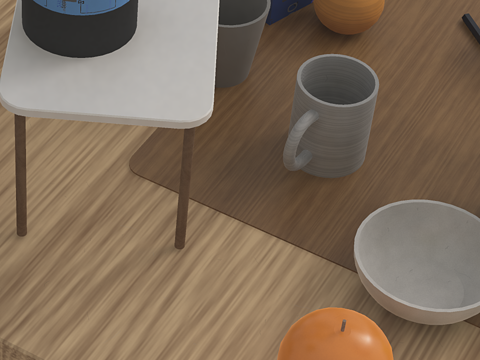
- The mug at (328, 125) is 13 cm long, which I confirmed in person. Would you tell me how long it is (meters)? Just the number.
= 0.13
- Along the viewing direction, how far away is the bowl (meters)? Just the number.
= 1.54
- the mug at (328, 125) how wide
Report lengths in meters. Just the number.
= 0.08
